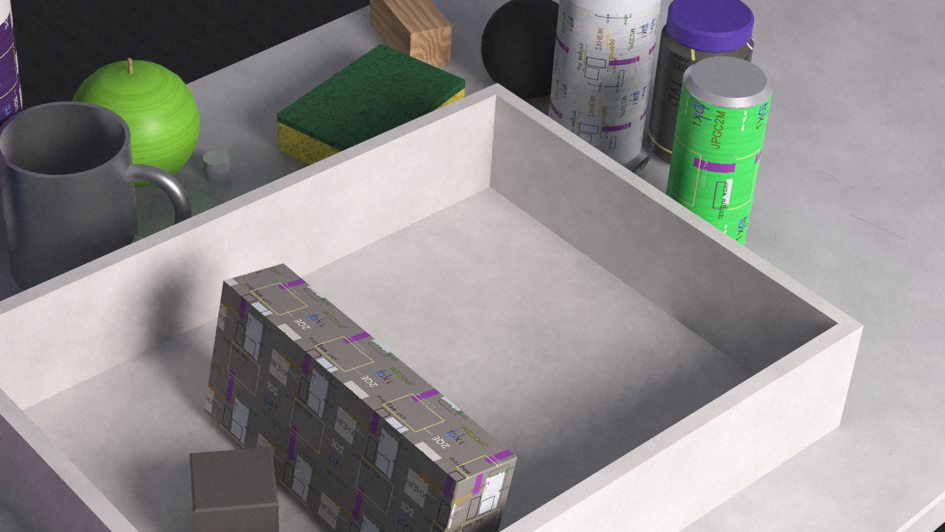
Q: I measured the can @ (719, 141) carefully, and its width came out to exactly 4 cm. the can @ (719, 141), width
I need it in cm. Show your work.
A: Actual size ≈ 4.0 cm (given)
So the width is 4.0 cm.
